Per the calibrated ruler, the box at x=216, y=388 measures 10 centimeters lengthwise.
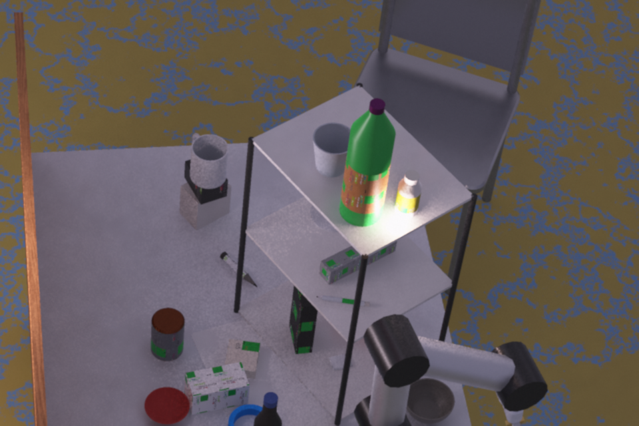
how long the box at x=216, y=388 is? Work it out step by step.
Physical size ≈ 10.0 cm (from the question)
Answer: 10.0 cm
